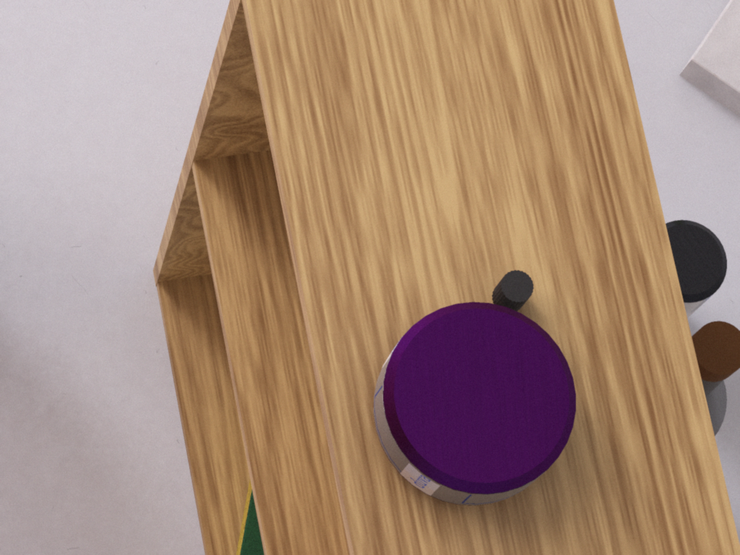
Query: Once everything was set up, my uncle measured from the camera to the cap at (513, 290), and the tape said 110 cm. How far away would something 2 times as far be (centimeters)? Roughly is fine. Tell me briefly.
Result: That comes to 220 cm.
